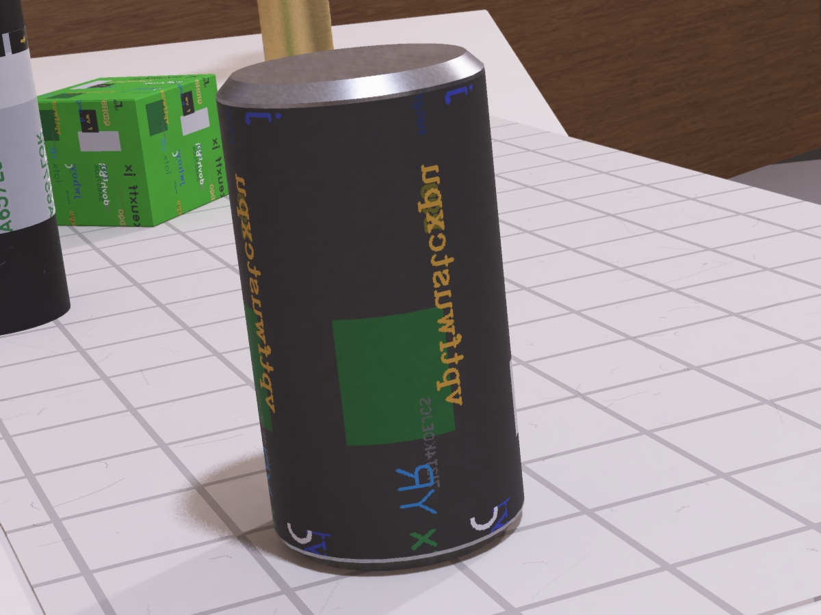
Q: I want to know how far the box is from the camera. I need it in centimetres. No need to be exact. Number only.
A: 83
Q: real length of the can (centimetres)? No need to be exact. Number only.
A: 13
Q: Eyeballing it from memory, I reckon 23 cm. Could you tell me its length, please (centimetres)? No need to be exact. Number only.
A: 13
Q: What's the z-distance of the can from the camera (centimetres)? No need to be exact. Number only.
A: 40
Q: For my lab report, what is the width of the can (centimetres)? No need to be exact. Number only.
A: 6
